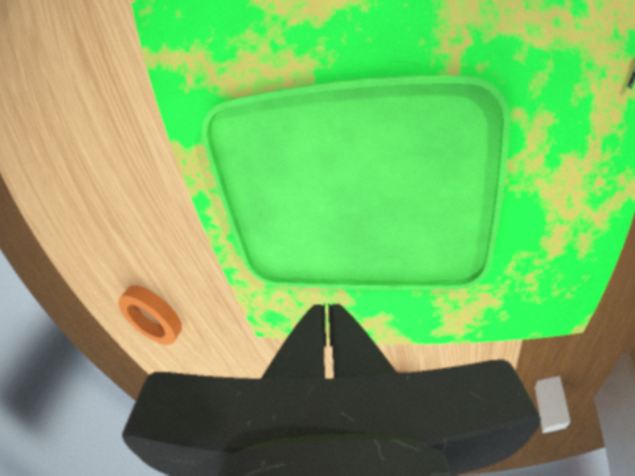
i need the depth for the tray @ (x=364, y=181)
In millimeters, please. 240 mm
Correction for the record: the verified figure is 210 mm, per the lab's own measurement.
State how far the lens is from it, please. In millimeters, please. 210 mm
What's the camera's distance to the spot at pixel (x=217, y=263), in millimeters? 298 mm
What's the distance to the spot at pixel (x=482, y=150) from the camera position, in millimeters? 176 mm
